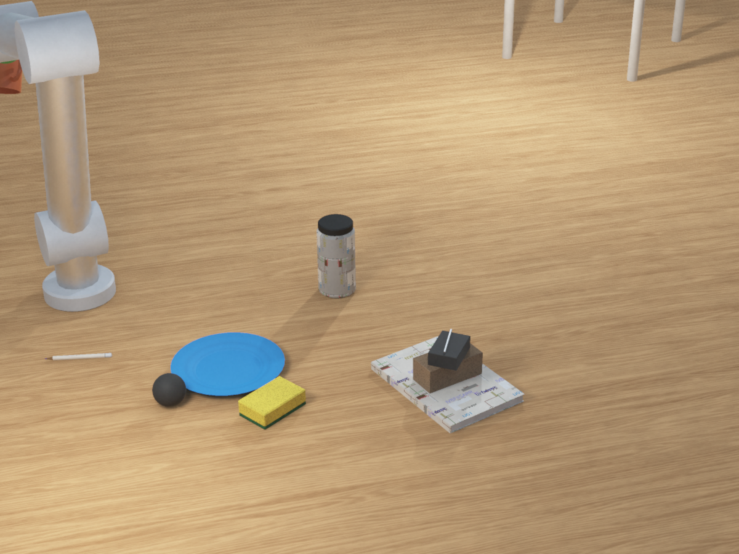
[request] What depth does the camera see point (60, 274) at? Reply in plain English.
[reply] The range from the camera to point (60, 274) is 7.7 feet.
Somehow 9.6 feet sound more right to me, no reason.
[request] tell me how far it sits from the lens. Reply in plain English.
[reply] The z-distance from the camera to point (60, 274) is 7.7 feet.
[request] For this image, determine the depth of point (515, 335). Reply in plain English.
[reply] The depth of point (515, 335) is 7.4 feet.
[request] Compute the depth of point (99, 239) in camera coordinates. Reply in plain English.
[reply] Point (99, 239) has a depth from the camera of 7.6 feet.
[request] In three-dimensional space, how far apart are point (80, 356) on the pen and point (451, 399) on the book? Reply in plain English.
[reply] The segment joining point (80, 356) on the pen and point (451, 399) on the book has a length of 2.2 feet.
